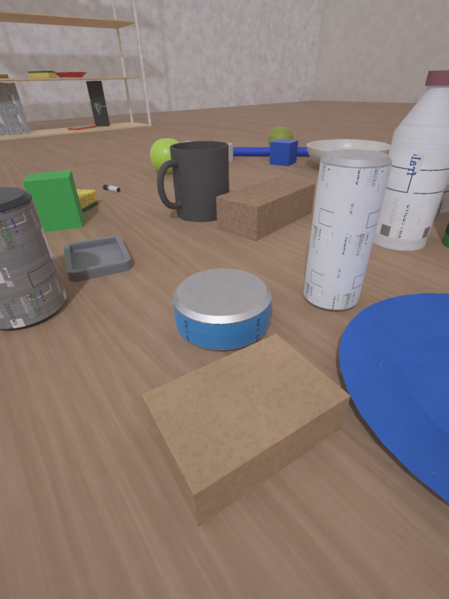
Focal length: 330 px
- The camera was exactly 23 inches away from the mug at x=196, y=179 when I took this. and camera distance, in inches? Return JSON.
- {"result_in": 23}
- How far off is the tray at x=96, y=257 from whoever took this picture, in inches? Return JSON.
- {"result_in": 19.8}
